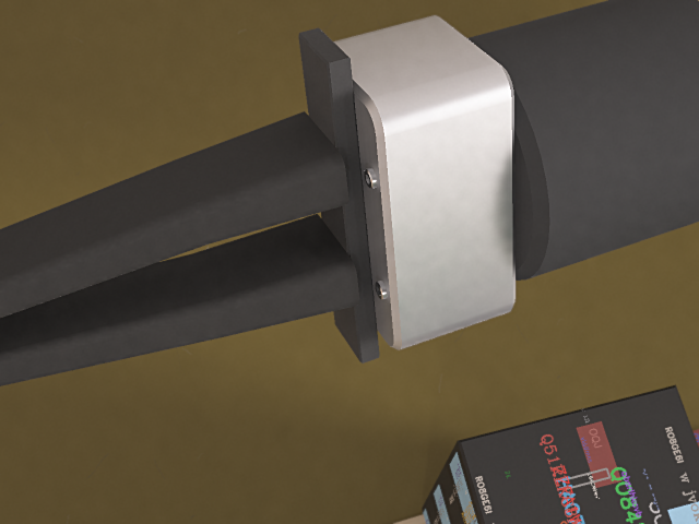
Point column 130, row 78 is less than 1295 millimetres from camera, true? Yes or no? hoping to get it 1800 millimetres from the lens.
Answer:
Yes.
